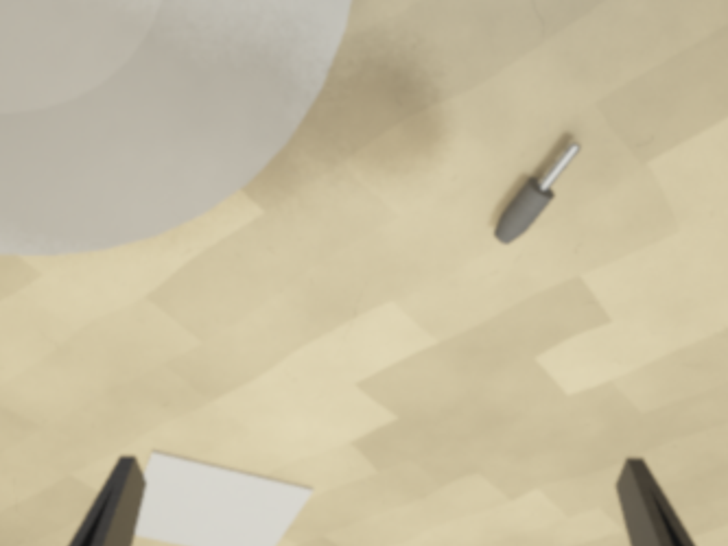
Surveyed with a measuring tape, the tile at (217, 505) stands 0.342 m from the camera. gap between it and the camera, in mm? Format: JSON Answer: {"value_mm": 342}
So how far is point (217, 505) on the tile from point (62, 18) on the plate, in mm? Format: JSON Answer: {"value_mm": 247}
